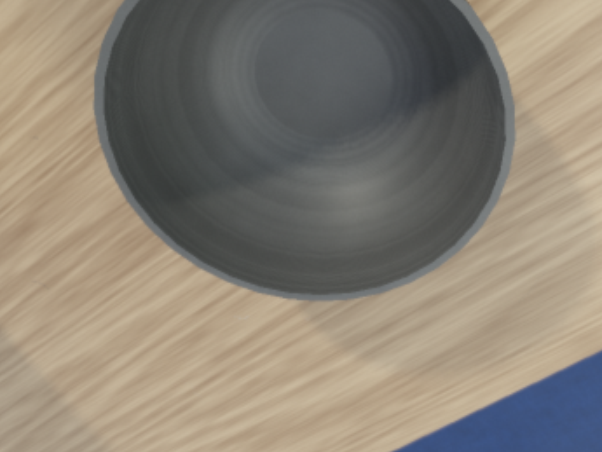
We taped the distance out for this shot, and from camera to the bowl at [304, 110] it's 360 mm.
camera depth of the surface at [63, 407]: 517 mm
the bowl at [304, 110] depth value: 360 mm
